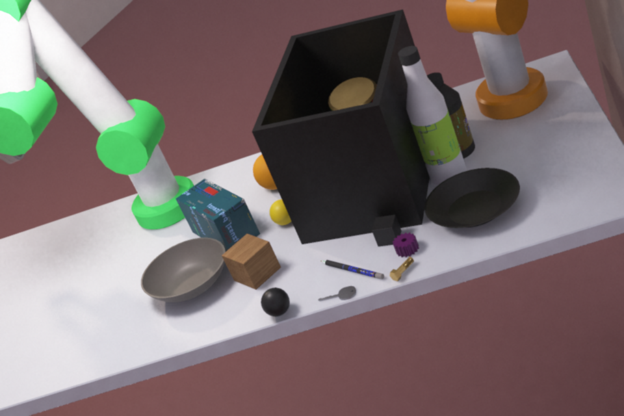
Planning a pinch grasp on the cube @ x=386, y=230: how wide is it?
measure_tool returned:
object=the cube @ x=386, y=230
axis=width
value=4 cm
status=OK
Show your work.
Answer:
Real span ≈ 4.0 cm (as stated)
No estimate is needed, so the answer is 4.0 cm.
